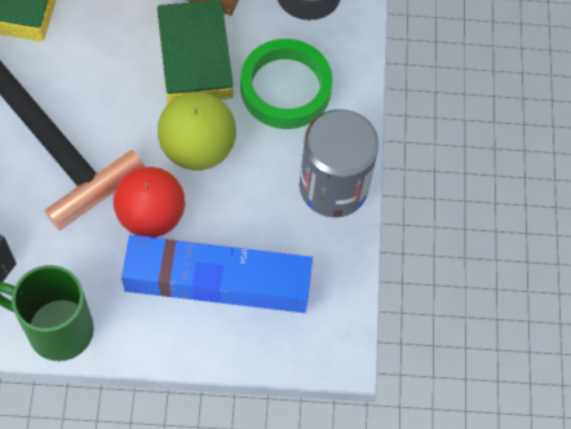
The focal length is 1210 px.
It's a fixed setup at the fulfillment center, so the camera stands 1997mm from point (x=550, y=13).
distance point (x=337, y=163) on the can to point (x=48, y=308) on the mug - 272mm
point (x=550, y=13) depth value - 1997mm
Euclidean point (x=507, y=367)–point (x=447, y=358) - 87mm
